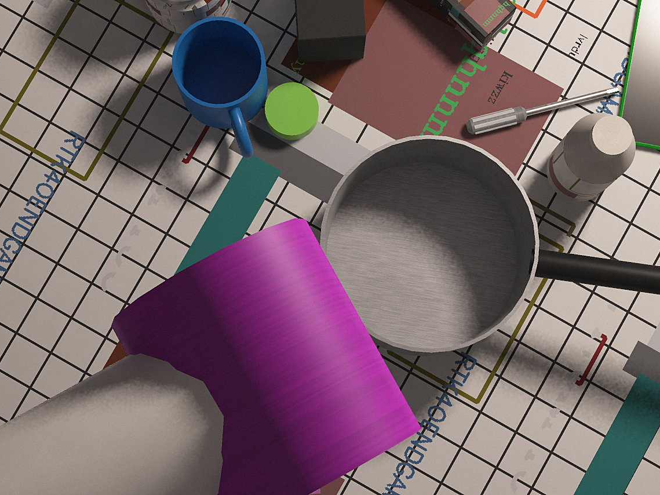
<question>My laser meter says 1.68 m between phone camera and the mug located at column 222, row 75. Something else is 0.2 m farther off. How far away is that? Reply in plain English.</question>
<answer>It works out to 1.88 m.</answer>
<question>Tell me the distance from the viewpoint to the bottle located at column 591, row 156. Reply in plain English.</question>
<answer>The range from the camera to the bottle located at column 591, row 156 is 1.51 m.</answer>
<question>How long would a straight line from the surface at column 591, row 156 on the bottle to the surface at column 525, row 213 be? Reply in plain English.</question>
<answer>In the real scene, the surface at column 591, row 156 on the bottle and the surface at column 525, row 213 are separated by 0.1 m, point to point.</answer>
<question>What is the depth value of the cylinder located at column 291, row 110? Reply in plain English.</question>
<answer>The camera depth at the cylinder located at column 291, row 110 is 1.65 m.</answer>
